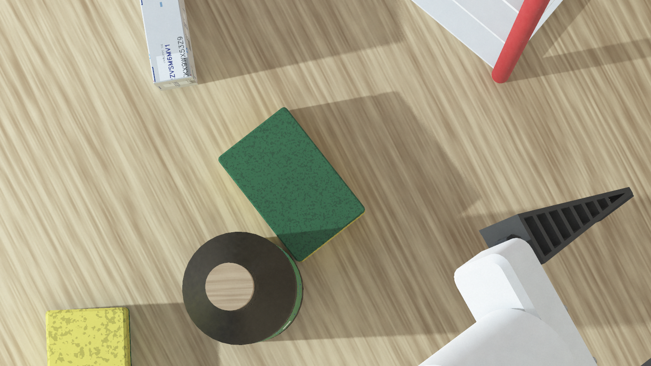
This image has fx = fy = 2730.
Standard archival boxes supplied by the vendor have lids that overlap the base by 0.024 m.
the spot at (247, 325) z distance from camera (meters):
1.8
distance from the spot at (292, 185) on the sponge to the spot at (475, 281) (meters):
0.5
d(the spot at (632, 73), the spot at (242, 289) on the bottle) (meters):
0.4
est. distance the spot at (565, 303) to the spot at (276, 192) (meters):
0.2
